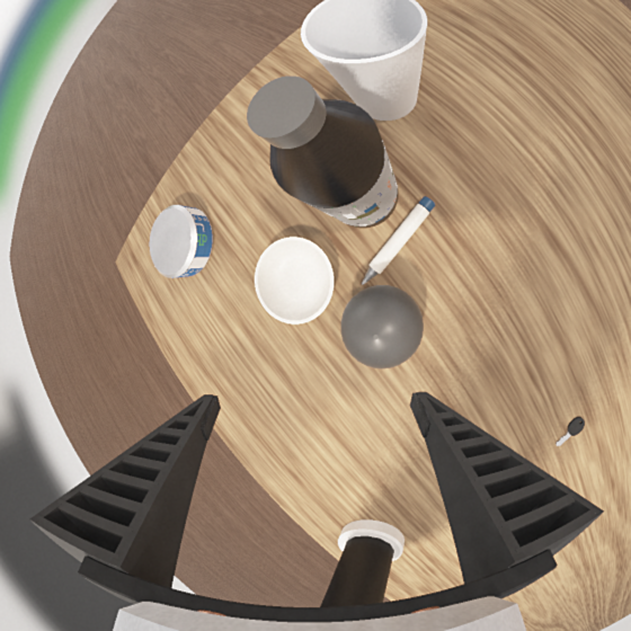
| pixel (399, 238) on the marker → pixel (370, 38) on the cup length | 184 mm. |
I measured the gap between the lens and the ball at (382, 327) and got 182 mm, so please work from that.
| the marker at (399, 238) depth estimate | 215 mm. |
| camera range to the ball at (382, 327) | 182 mm. |
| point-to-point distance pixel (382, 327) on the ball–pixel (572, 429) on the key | 239 mm. |
